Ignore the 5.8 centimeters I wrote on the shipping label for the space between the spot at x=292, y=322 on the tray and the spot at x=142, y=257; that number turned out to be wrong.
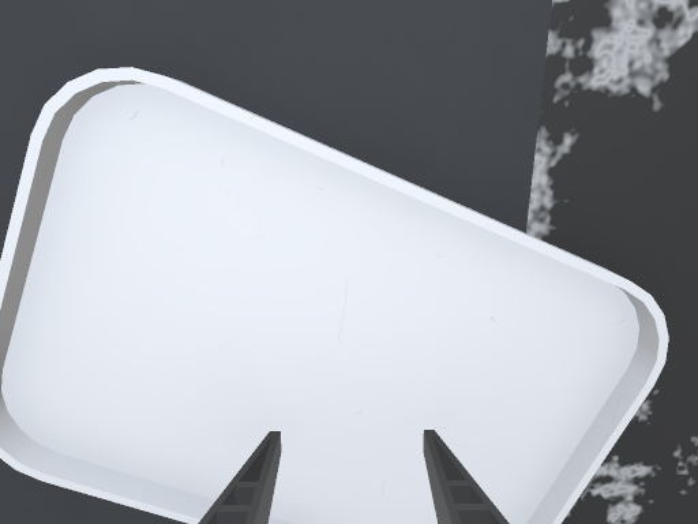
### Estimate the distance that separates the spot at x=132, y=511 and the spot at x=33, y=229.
about 9.4 centimeters

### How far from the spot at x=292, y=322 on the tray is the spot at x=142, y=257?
about 4.3 centimeters

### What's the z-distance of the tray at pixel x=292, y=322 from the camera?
about 12.8 centimeters

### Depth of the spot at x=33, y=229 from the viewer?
about 11.5 centimeters

